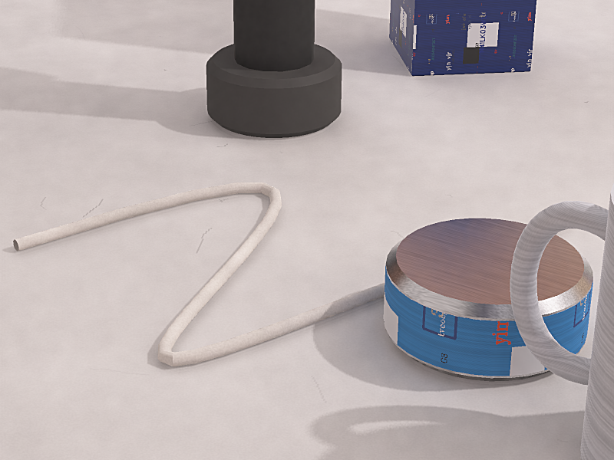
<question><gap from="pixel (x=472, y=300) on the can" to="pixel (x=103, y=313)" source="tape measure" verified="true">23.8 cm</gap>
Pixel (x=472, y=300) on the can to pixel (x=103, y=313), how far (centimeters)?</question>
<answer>23.8 cm</answer>
